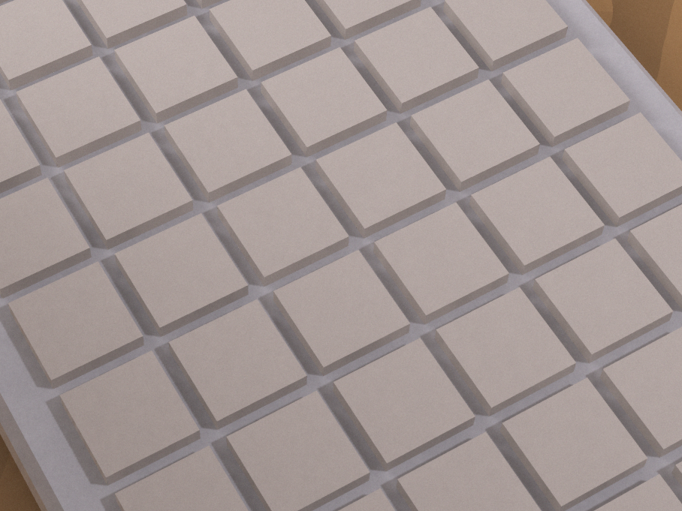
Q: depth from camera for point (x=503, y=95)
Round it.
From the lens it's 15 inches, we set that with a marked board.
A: The answer is 15 inches.
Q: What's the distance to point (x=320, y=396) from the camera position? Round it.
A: That's 13 inches.
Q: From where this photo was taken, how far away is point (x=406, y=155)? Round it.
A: That's 14 inches.
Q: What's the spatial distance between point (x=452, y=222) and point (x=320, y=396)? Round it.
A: 2 inches
